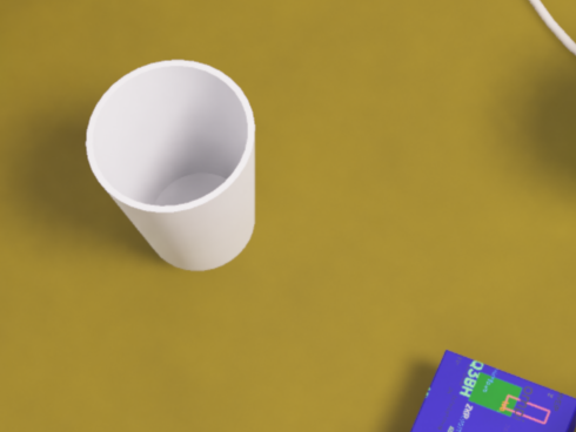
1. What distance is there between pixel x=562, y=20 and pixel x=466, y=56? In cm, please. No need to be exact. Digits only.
6
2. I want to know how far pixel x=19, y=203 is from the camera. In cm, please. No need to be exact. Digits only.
112
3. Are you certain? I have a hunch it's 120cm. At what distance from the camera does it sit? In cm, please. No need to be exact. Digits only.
112
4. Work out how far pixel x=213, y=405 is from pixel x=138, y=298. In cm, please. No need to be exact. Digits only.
7
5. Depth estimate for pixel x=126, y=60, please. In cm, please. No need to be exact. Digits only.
115
